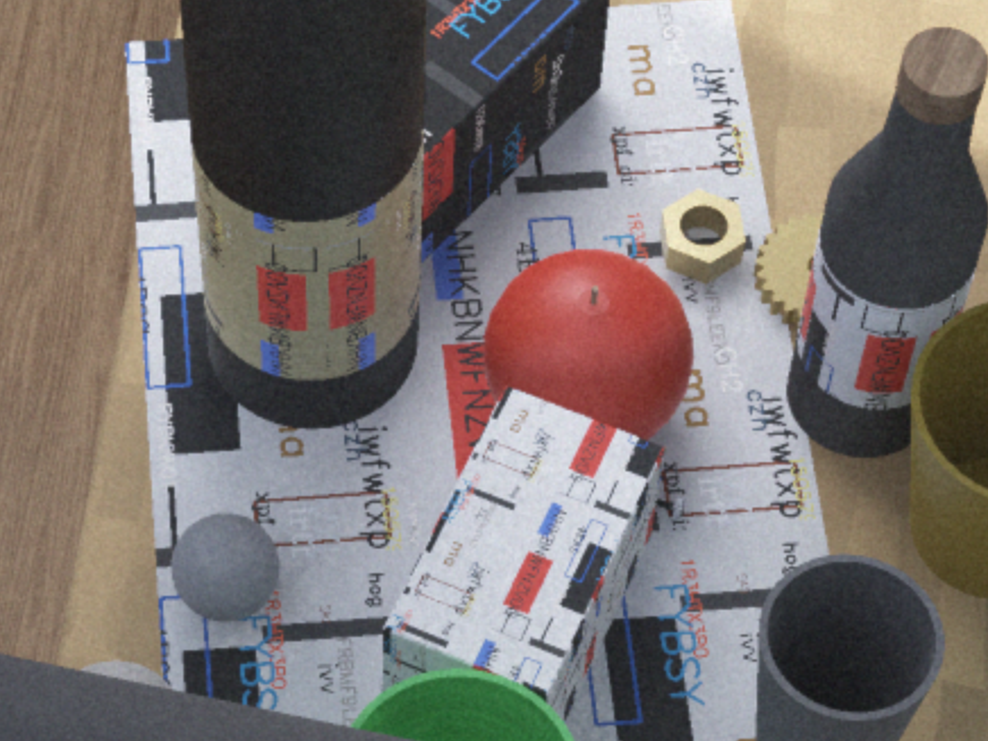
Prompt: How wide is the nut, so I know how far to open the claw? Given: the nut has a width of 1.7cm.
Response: 1.7cm

